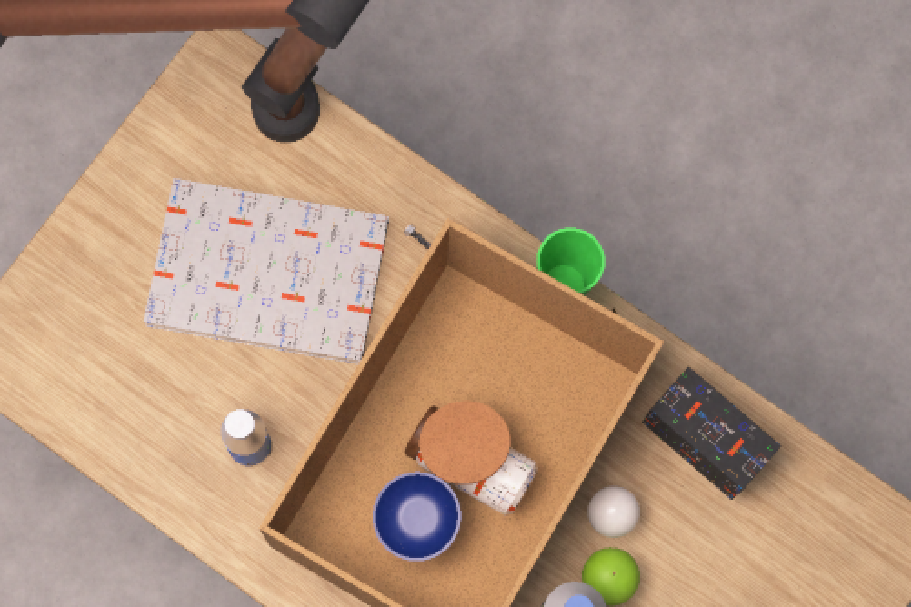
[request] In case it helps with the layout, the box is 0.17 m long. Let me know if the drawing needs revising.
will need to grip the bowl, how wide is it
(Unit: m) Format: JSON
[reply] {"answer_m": 0.12}
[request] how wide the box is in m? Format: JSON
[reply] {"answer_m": 0.1}
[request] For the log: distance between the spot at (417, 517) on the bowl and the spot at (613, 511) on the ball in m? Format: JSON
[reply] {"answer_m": 0.27}
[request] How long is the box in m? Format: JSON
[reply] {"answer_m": 0.17}
